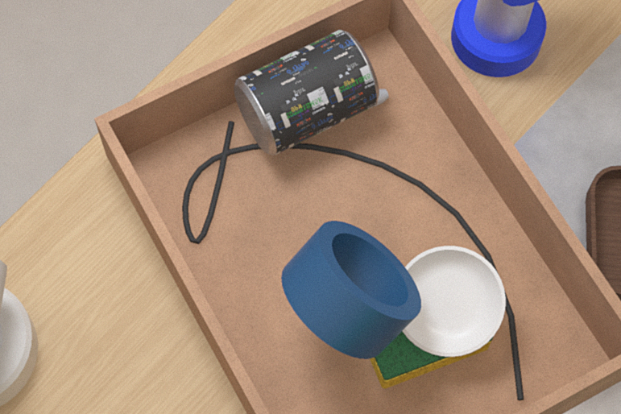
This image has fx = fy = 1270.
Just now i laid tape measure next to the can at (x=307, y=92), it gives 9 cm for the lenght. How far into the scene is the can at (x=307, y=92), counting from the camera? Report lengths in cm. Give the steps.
Physical size = 9.0 cm (given)
Opposite edges: (245, 122), (369, 61)
Size in pixels = √((369 − 245)² + (122 − 61)²) = 138 px
Distance = focal length × physical size / size in pixels = 1270 × 9.0 / 138 = 82.8 cm
